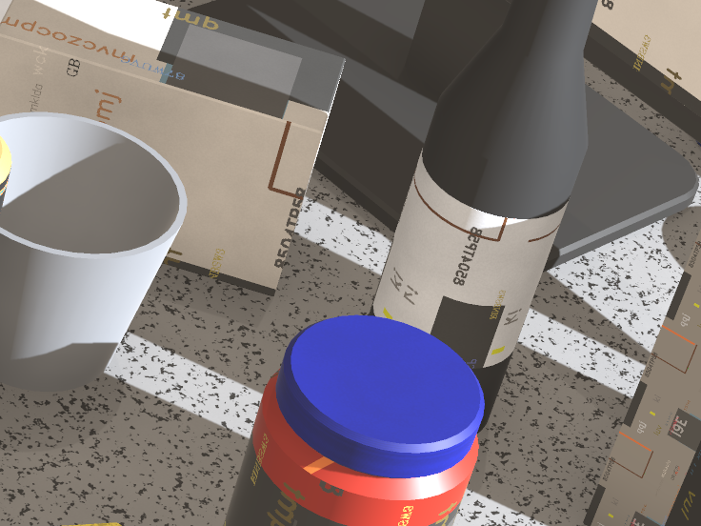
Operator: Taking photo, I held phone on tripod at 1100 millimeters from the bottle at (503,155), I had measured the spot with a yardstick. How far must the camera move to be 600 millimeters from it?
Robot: It works out to 500 millimeters.
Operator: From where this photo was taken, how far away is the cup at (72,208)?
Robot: That's 1180 millimeters.
